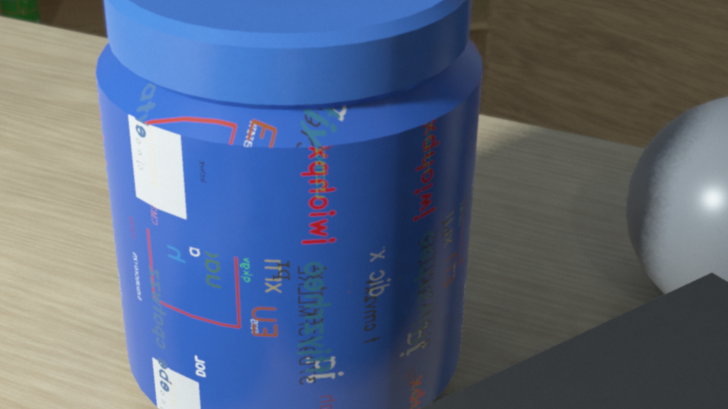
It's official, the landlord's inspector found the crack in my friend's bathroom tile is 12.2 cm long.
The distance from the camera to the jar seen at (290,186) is 21.5 cm.
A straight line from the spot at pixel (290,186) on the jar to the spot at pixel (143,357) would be 6.6 cm long.
